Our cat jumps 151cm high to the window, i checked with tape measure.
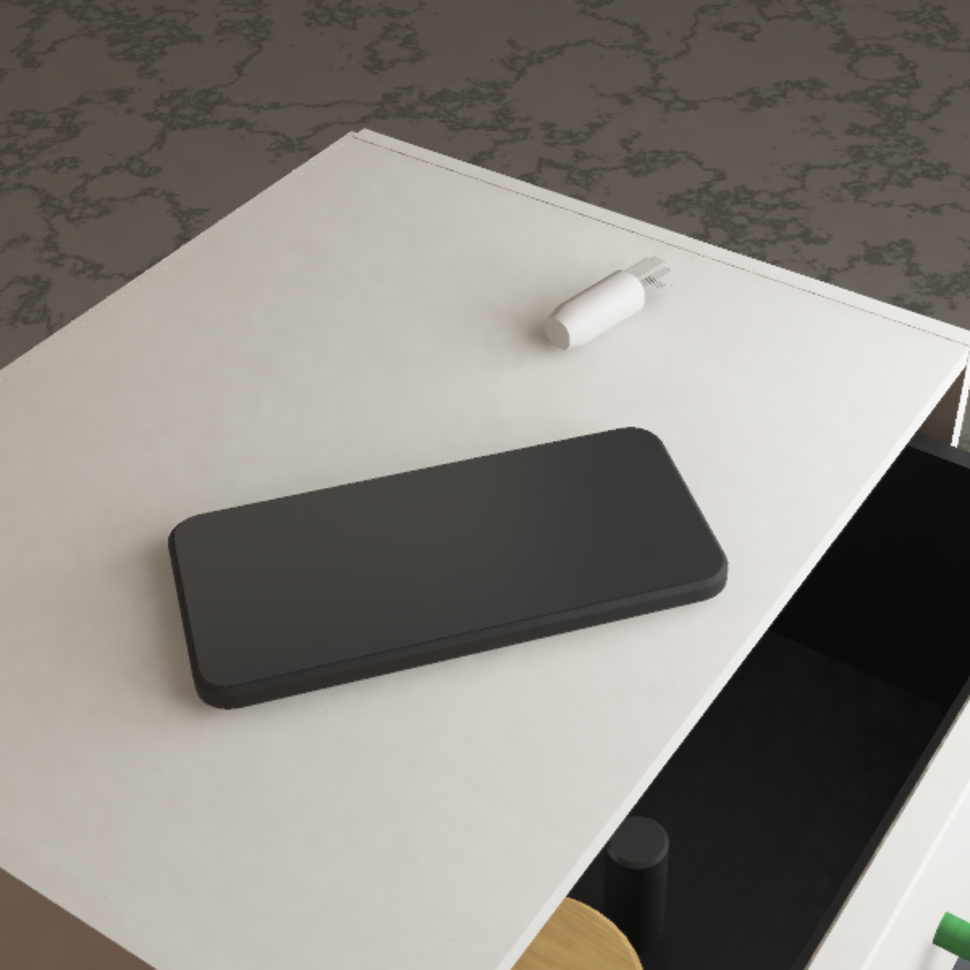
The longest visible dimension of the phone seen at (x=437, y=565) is 14cm.
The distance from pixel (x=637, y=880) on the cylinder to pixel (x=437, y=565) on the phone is 13cm.
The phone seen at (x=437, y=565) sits 44cm from the camera.
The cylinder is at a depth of 50cm.
